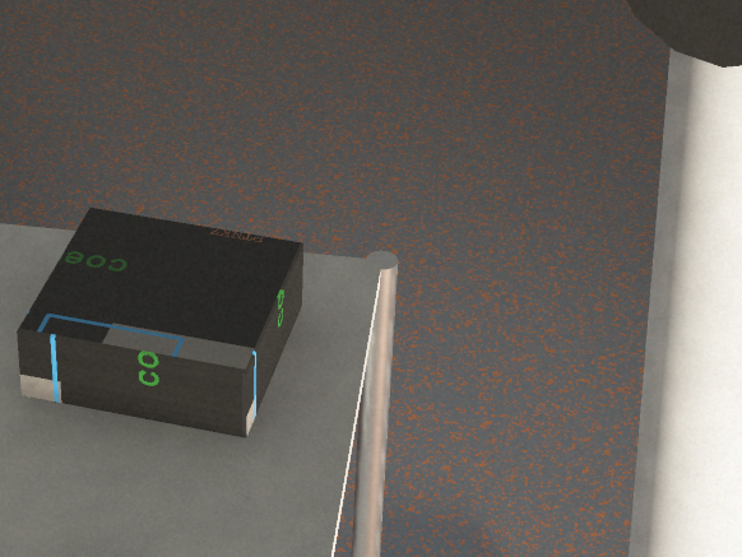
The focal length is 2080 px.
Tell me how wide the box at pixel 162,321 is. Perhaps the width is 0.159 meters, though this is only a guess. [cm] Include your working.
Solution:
Distance from the camera ~ 68.5 cm
Edges: (38, 295), (286, 342)
Size in the image = sqrt((286 - 38)**2 + (342 - 295)**2) = 252 px
Real size = distance from the camera * size in the image / focal length = 68.5 * 252 / 2080 = 8.3 cm
